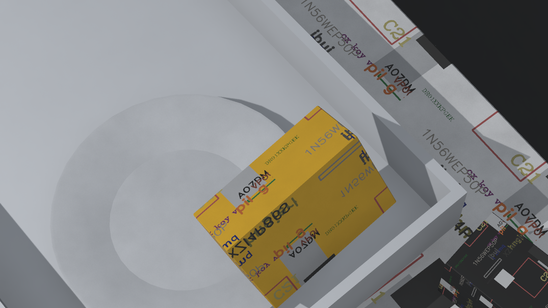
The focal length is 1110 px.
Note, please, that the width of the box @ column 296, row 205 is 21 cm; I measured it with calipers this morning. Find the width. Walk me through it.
Actual size ≈ 21.0 cm (from the question)
So the width is 21.0 cm.
